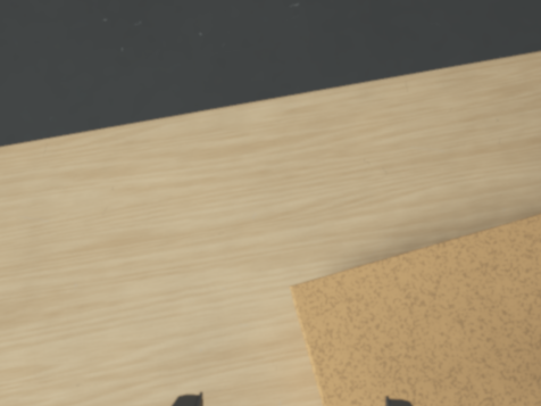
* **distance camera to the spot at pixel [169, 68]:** 34 centimetres
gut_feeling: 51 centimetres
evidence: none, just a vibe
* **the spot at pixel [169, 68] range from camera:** 34 centimetres
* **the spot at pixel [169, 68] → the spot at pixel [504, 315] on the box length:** 23 centimetres
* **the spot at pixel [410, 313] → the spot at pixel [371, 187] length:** 8 centimetres
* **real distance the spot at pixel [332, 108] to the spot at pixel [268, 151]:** 4 centimetres
